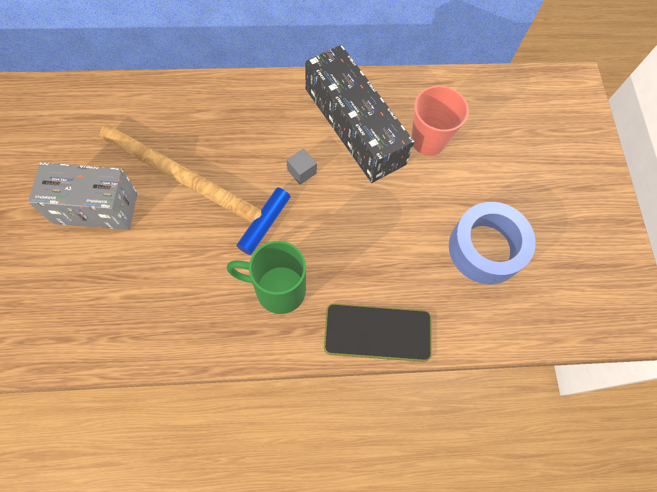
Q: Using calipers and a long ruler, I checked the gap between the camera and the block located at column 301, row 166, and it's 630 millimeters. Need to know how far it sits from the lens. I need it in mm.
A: 630 millimeters
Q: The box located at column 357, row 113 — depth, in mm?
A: 625 millimeters
